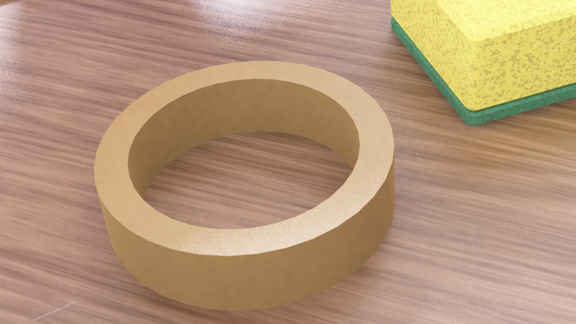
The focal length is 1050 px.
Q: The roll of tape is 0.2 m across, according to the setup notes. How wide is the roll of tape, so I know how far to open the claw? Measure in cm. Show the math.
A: Actual size = 20.0 cm (as stated)
No estimate is needed, so the answer is 20.0 cm.
